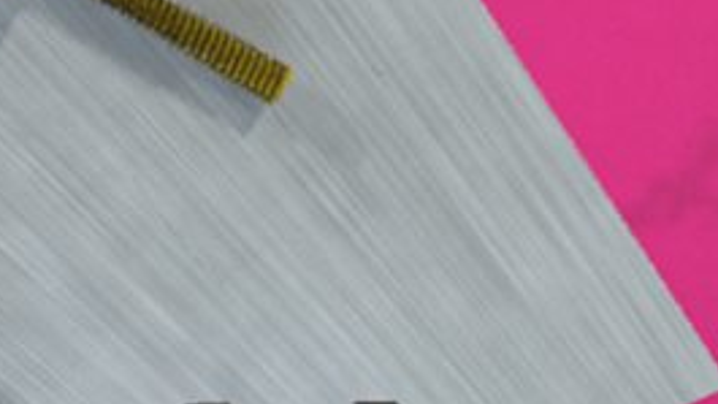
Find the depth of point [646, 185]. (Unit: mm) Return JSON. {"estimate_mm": 183}
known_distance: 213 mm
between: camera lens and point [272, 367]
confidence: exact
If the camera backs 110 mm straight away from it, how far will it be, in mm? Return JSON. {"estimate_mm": 323}
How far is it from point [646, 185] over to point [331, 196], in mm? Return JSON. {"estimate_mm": 65}
